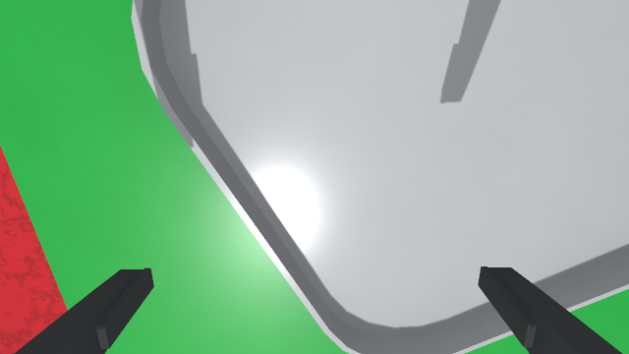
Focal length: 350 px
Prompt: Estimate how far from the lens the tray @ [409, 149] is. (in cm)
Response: I'd estimate 16.1 centimeters.

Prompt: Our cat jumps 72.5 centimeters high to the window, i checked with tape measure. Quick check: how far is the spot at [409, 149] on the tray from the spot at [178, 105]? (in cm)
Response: It's about 10.2 centimeters.

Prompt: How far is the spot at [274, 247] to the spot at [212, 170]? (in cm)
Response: Just about 4.7 centimeters.

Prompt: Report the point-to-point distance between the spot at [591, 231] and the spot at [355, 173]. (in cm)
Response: About 13.1 centimeters, straight-line.

